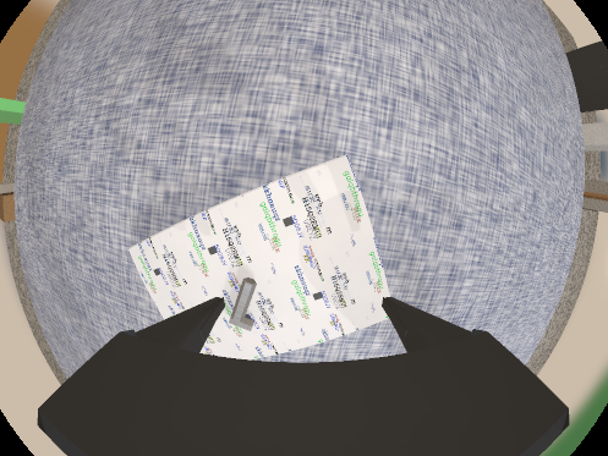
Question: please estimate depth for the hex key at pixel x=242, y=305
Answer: Maybe 13.1 centimetres.

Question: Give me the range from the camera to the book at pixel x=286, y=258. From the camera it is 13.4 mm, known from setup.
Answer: That 13.4 mm doesn't fit this picture. I'd estimate 13.4 centimetres.

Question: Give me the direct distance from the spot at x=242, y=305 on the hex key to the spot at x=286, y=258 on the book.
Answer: approx 4.2 centimetres

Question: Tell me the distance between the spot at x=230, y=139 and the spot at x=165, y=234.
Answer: It's about 7.8 centimetres.

